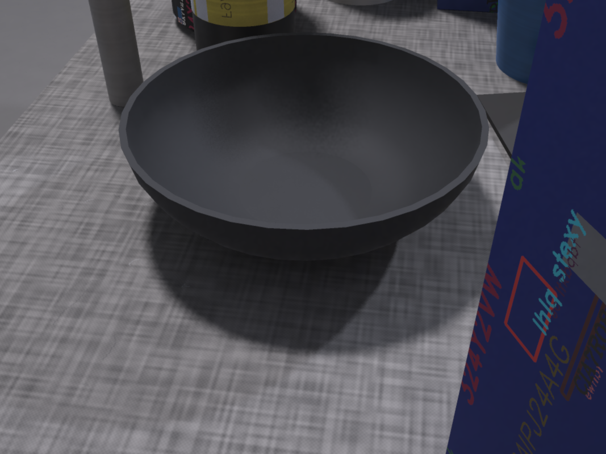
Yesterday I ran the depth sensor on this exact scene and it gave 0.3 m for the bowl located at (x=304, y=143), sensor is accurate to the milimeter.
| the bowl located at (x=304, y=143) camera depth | 0.3 m |
